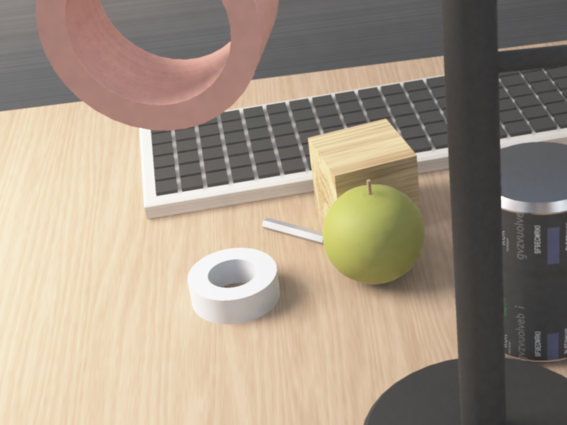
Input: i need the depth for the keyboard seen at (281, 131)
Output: 93.9 centimeters
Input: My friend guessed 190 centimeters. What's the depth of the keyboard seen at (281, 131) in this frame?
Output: 93.9 centimeters
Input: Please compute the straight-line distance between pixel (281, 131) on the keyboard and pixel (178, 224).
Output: 12.2 centimeters
